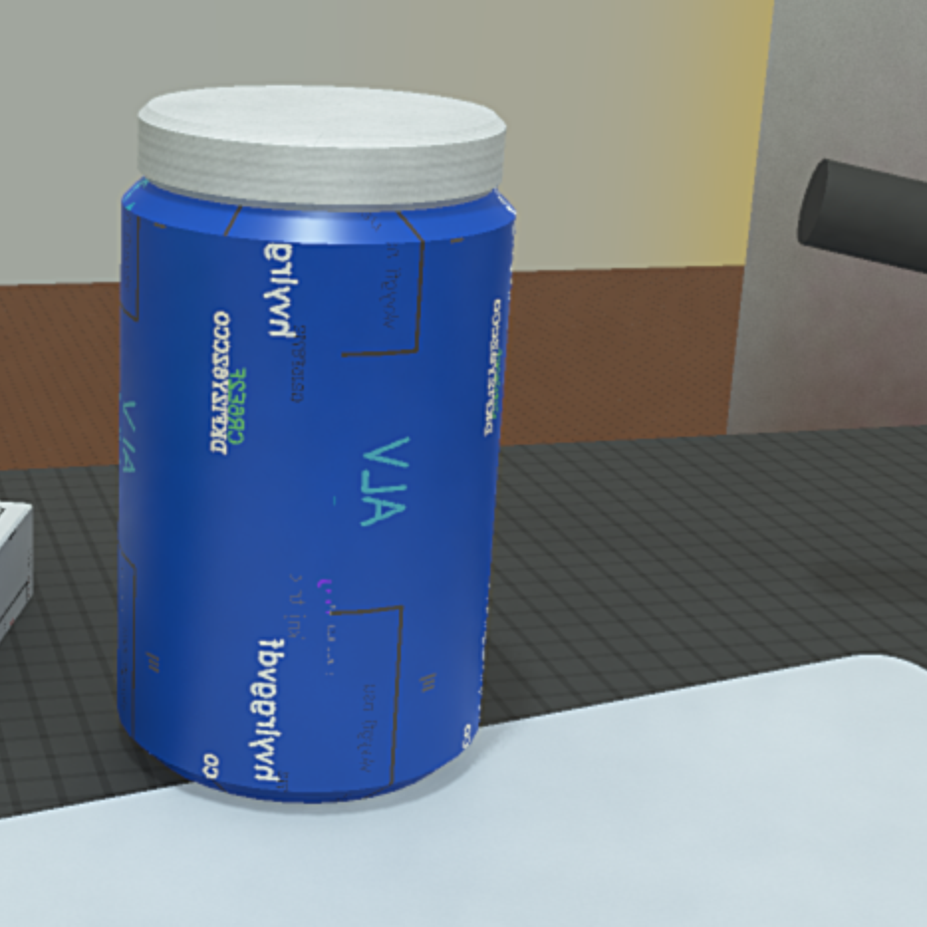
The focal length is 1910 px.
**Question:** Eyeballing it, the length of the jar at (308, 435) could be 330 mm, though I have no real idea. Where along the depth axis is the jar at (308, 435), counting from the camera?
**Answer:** Around 379 mm

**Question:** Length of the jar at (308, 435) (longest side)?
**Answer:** Around 153 mm

